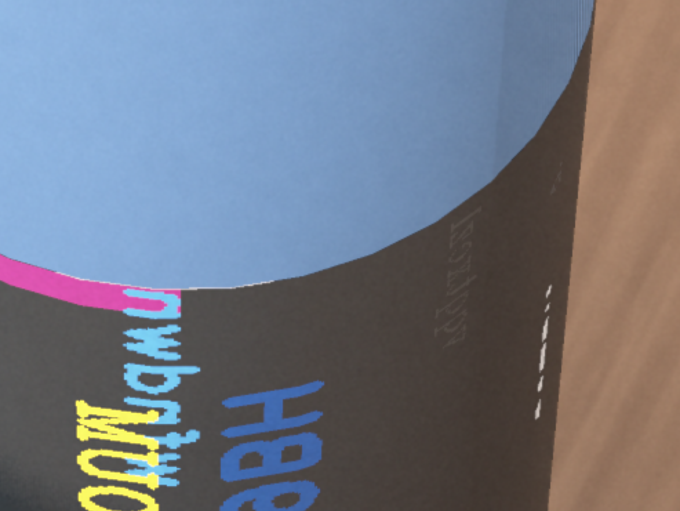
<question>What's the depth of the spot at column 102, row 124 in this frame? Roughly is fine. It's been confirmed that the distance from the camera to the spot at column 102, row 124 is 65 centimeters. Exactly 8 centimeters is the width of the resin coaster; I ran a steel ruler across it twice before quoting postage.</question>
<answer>The camera is separated from the spot at column 102, row 124 by 65 centimeters.</answer>
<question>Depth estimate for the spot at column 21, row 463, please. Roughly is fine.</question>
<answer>The z-distance from the camera to the spot at column 21, row 463 is 71 centimeters.</answer>
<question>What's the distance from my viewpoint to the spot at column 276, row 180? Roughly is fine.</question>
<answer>Along the camera's viewing axis, the spot at column 276, row 180 is 66 centimeters out.</answer>
